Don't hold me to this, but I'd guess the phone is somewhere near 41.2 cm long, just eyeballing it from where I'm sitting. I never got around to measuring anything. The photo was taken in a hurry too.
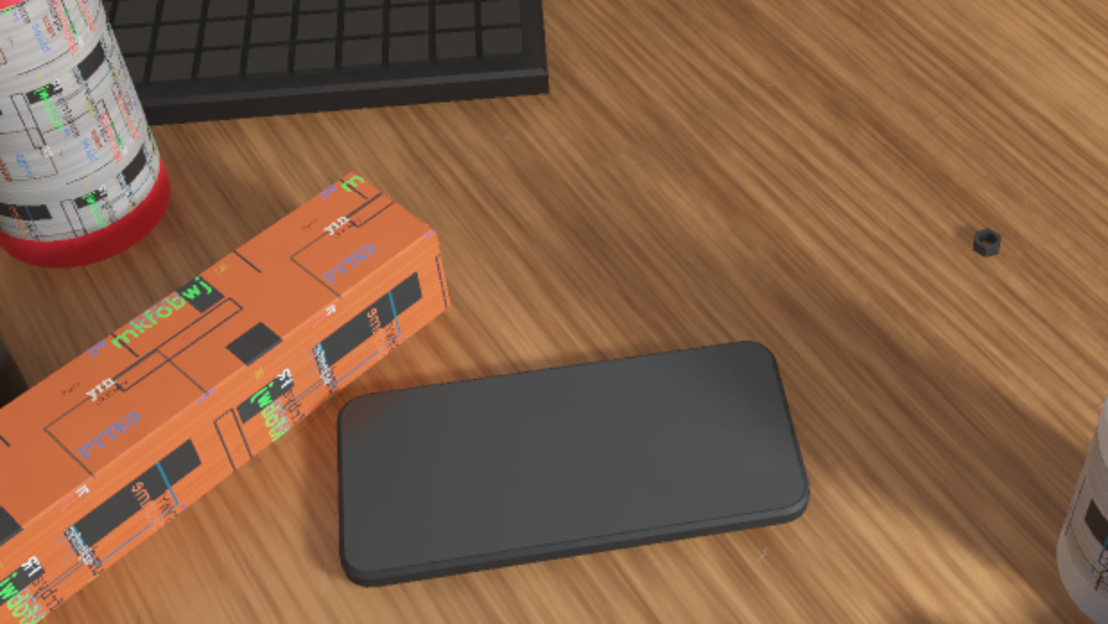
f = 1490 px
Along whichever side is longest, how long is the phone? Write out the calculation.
Depth: about 48.8 cm
Edges: (339, 495), (793, 425)
Span in the image = sqrt((793 - 339)^2 + (495 - 425)^2) = 459 px
Physical span = depth * span in the image / focal length = 48.8 * 459 / 1490 = 15.0 cm
